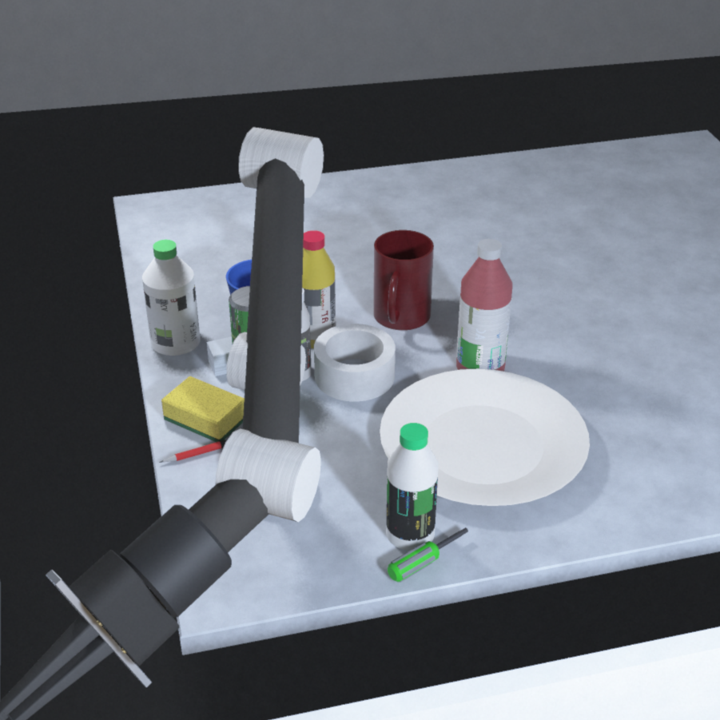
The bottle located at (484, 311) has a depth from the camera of 1.469 m.
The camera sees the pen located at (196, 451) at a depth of 1.411 m.
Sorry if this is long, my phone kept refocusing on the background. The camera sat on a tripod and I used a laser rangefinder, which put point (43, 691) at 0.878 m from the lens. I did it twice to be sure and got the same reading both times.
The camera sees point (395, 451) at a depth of 1.239 m.
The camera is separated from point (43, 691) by 0.878 m.
